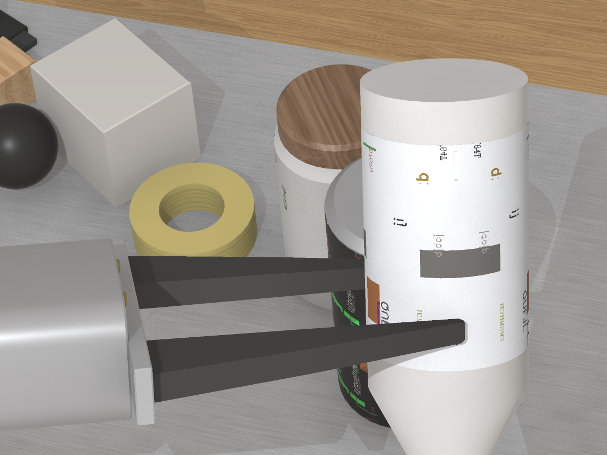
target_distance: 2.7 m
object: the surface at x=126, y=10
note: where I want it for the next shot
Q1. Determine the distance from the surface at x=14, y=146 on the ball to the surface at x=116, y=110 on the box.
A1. 0.055 m

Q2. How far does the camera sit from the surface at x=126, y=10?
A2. 2.39 m

